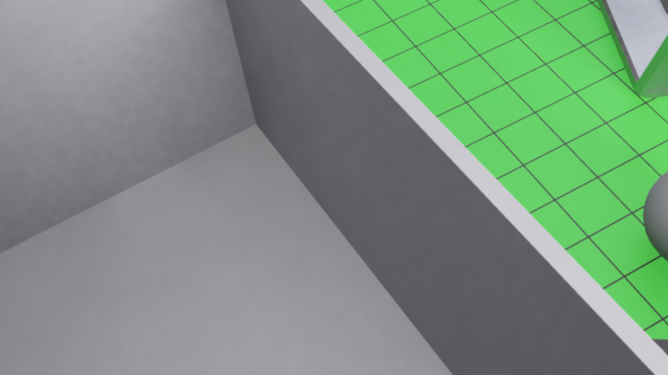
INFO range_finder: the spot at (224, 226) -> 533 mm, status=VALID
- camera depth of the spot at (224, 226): 533 mm
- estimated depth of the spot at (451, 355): 447 mm
